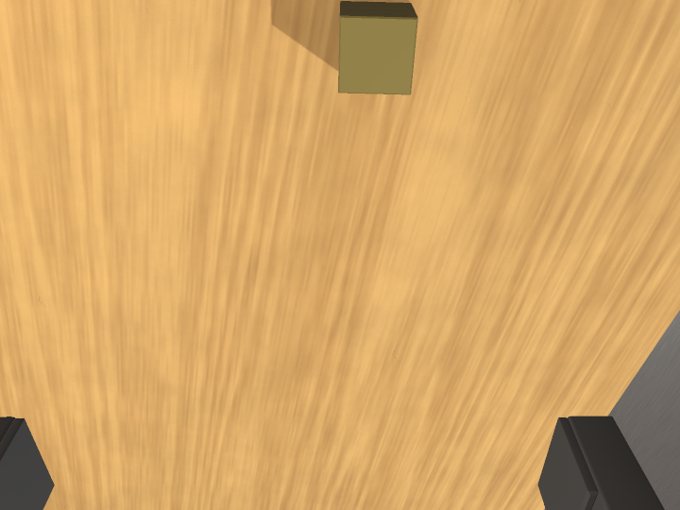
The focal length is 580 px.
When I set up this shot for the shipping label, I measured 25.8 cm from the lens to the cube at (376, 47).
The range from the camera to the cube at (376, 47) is 25.8 cm.
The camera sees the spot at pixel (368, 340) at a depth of 40.2 cm.
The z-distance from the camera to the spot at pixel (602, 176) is 33 cm.
